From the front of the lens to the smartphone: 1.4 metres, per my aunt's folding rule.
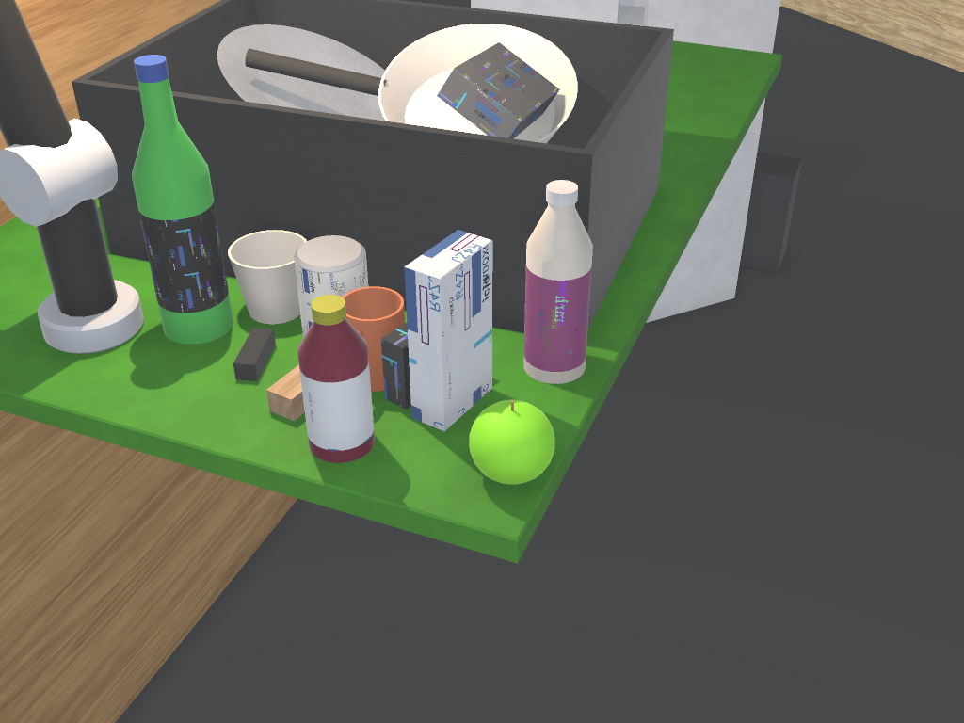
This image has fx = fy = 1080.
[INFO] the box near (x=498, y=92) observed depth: 1.189 metres
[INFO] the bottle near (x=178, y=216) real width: 0.075 metres
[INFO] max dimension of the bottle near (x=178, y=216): 0.305 metres
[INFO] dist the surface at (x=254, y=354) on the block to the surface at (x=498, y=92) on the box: 0.392 metres
